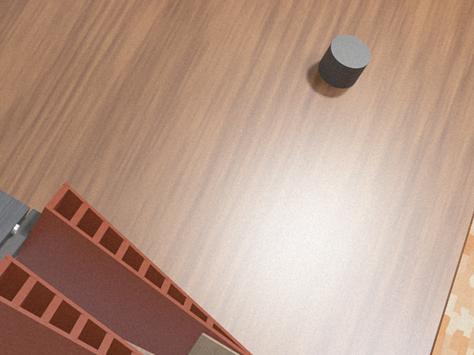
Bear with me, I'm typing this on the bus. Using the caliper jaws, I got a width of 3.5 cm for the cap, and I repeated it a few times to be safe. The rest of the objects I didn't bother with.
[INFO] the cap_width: 3.5 cm
